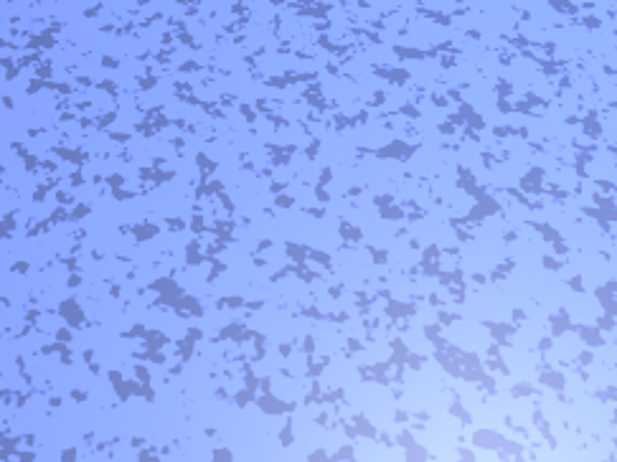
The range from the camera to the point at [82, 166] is 24.7 centimetres.
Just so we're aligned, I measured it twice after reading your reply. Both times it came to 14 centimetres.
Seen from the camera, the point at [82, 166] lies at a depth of 14 centimetres.
